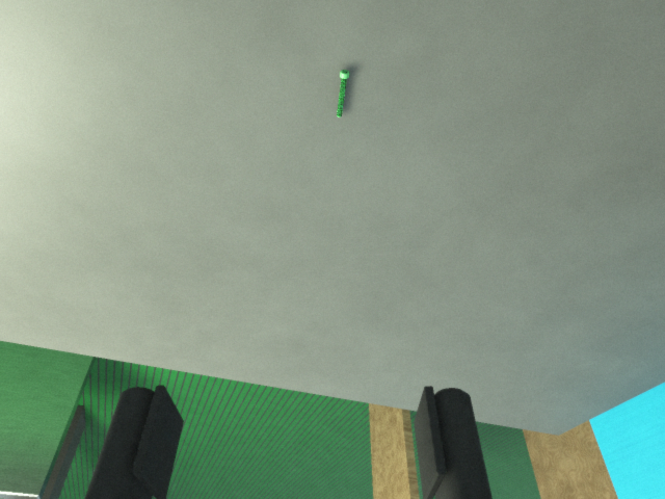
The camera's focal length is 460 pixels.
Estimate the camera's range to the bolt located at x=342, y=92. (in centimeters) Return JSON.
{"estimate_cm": 23.6}
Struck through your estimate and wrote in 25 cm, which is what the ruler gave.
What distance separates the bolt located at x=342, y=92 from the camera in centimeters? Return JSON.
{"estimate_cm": 25}
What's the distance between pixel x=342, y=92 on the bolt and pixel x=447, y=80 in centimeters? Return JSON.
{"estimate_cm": 5.7}
